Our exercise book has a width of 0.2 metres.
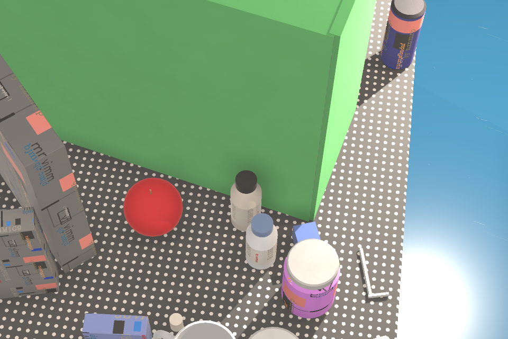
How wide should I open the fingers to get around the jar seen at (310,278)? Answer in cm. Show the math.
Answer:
Distance ≈ 122.1 cm
Edge pixels: (283, 273), (337, 282)
Apparent size = sqrt((337 - 283)^2 + (282 - 273)^2) = 55 px
Focal length ≈ 930 px
Physical size = distance * apparent size / focal length = 122.1 * 55 / 930 = 7.2 cm
